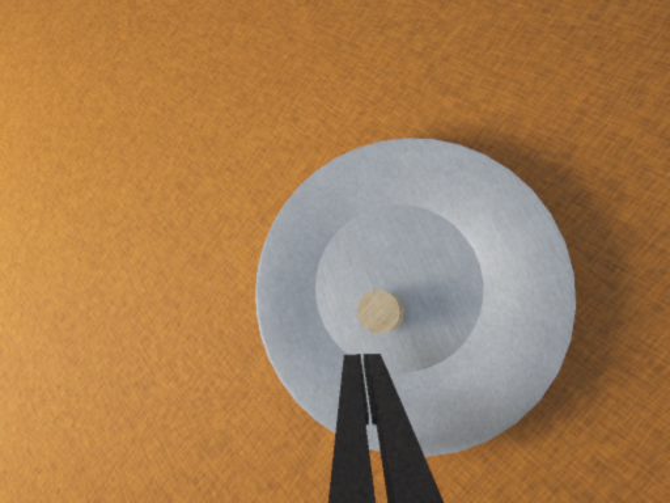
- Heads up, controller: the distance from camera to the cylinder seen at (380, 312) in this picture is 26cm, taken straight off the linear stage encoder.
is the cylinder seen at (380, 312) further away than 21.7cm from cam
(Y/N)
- Y
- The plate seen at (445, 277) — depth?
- approximately 27.3cm
